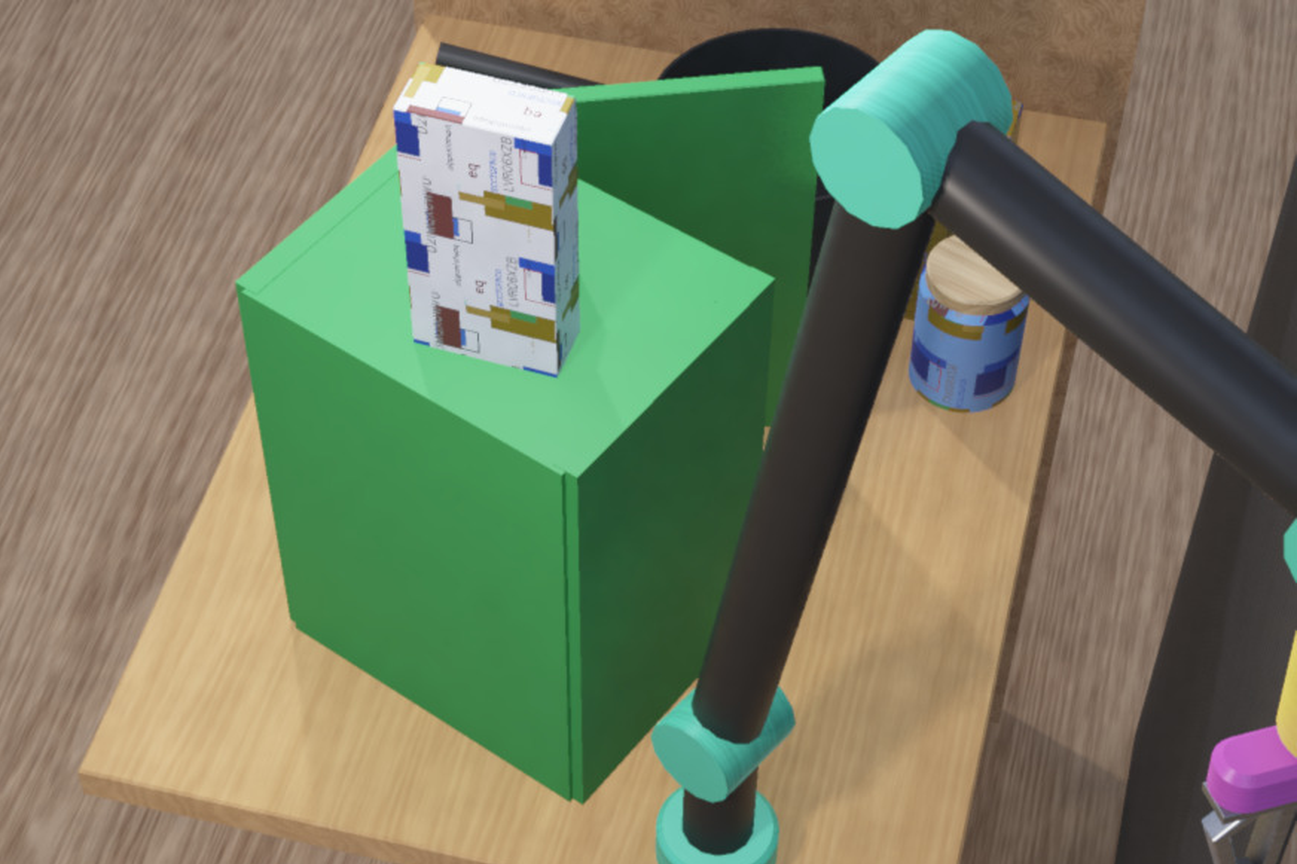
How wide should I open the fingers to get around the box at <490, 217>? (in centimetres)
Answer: 10 centimeters.
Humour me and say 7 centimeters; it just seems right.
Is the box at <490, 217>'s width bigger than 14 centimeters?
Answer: No.
